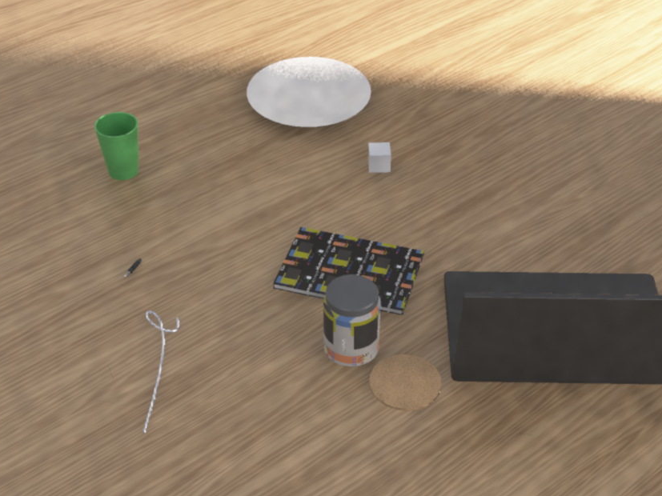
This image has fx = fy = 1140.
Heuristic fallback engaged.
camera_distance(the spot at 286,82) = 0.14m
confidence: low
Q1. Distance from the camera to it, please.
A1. 2.12m

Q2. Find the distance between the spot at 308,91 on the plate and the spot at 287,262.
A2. 0.47m

